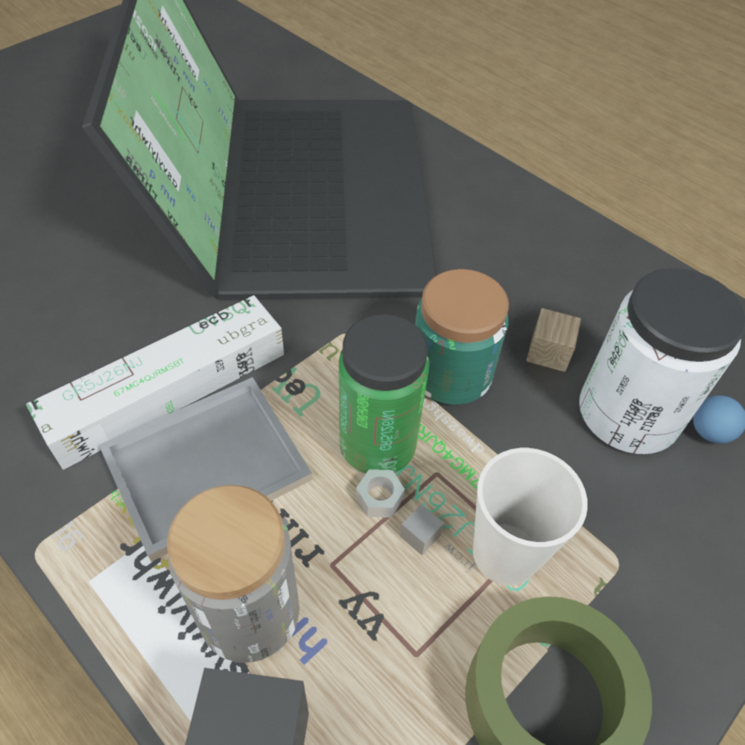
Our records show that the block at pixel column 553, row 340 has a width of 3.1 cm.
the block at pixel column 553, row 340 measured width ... 3.1 cm
